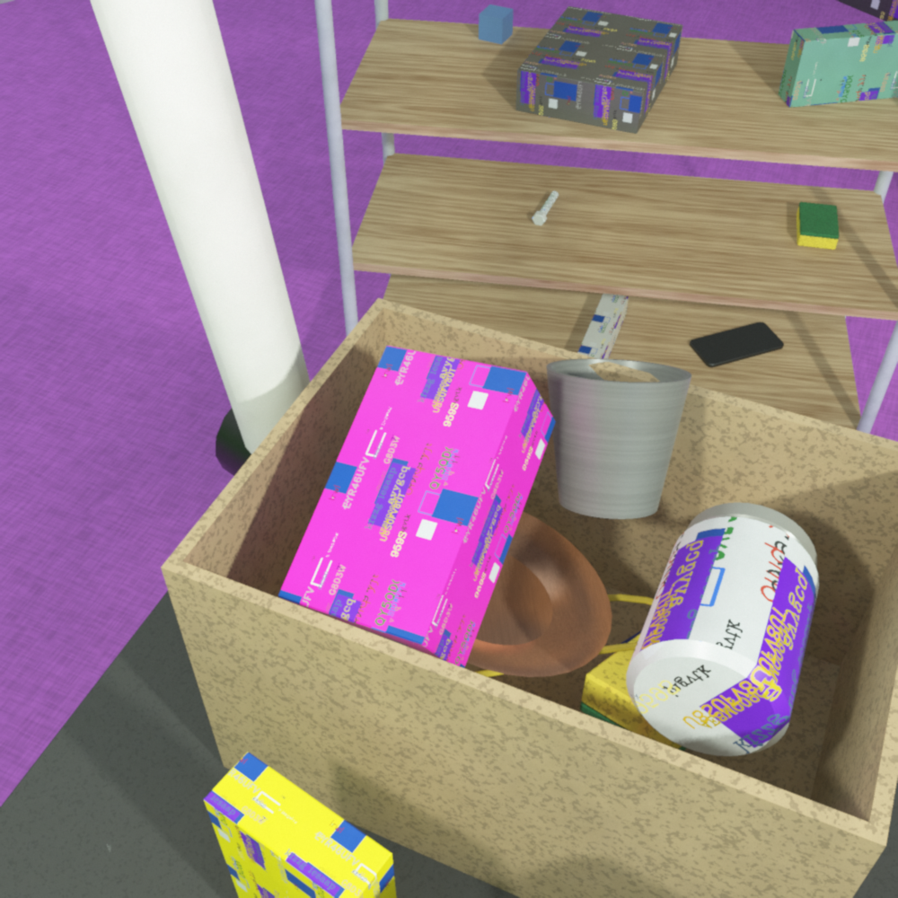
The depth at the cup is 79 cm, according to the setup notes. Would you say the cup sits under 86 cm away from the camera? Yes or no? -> Yes
